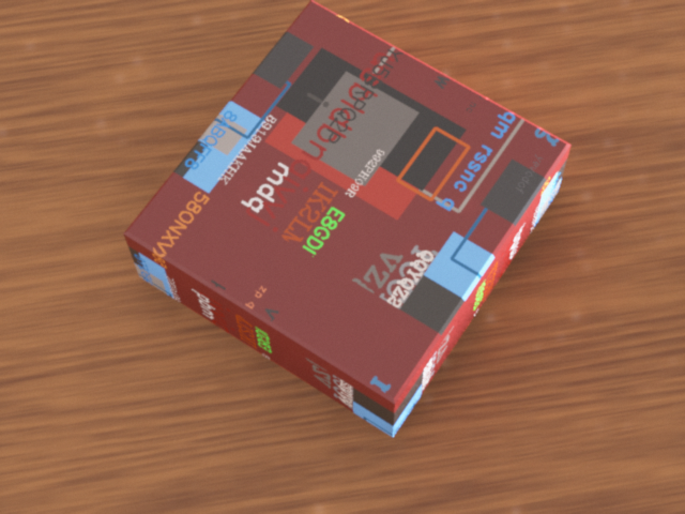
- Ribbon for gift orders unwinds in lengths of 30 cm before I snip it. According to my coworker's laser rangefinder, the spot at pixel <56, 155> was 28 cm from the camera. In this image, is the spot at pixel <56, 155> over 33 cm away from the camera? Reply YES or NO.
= NO.
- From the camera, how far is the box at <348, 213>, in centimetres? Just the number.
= 25
